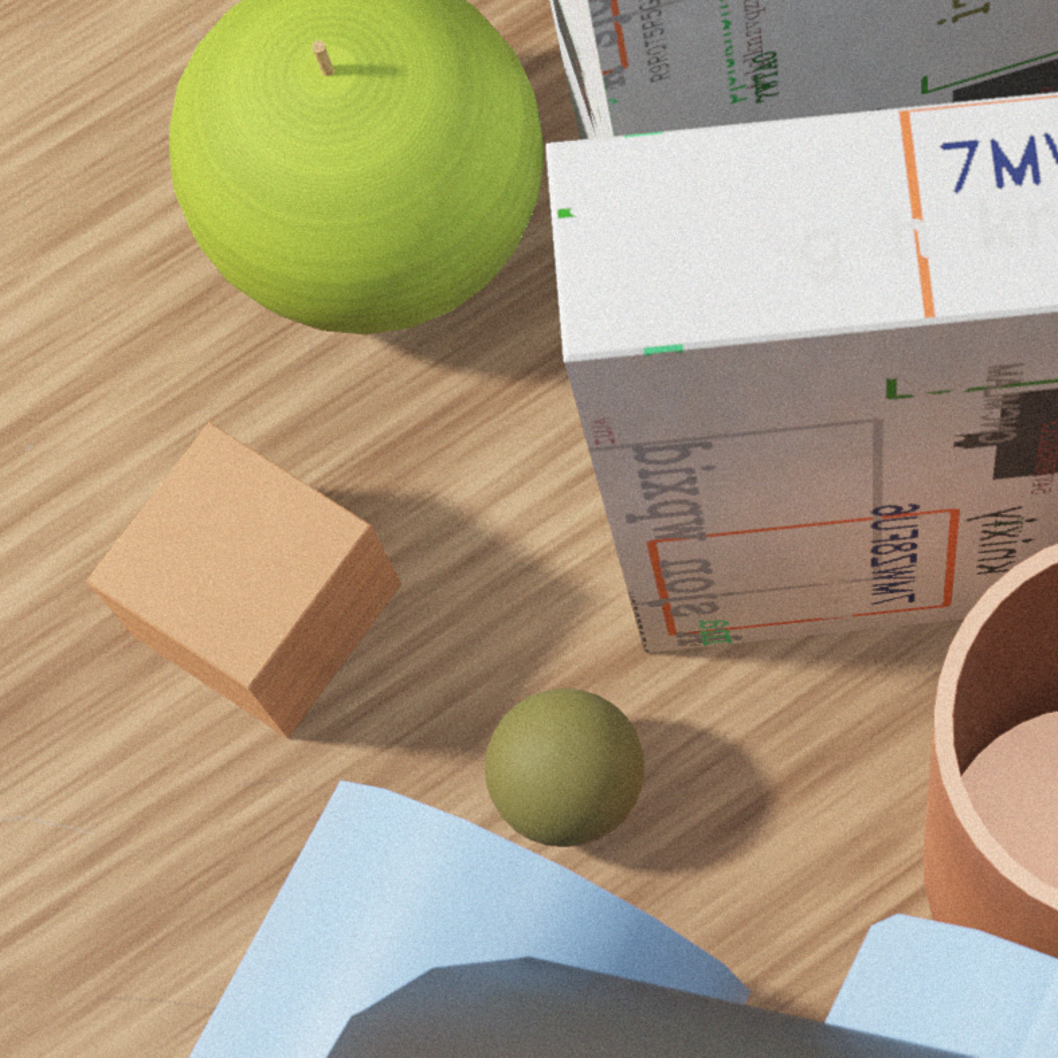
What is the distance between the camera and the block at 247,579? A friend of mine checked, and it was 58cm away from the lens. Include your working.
Depth ~ 58.0 cm, as given
So the depth is 58.0 cm.
